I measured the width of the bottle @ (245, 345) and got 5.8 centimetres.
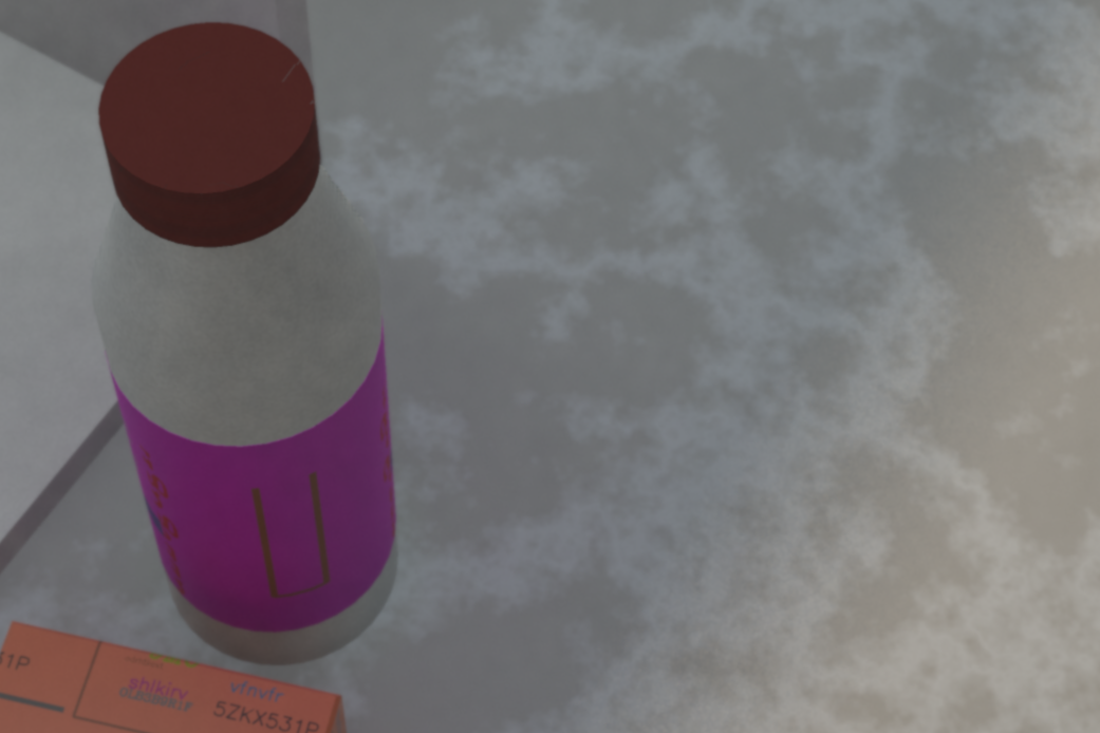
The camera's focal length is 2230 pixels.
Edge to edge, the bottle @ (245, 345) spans 5.8 centimetres.
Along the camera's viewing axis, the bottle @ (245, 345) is 44.3 centimetres out.
